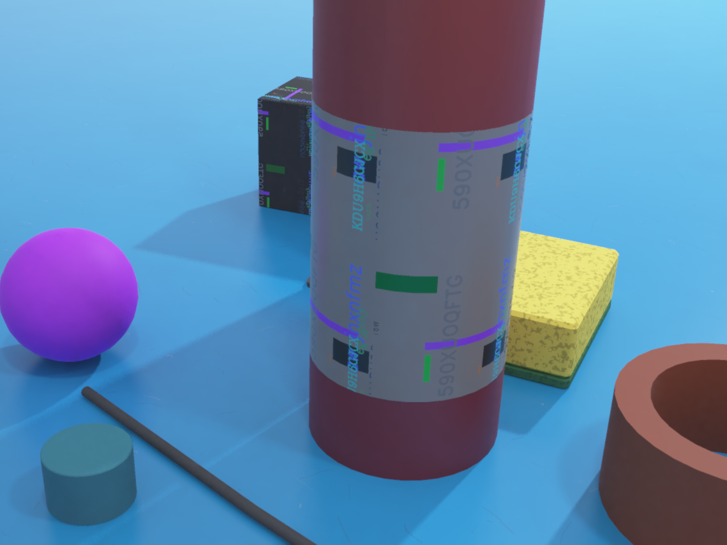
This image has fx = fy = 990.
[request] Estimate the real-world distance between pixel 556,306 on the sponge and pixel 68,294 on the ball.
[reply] 23.6cm.
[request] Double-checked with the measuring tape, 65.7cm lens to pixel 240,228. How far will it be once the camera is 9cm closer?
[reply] 56.7cm.
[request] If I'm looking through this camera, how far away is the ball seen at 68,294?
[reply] 46.2cm.
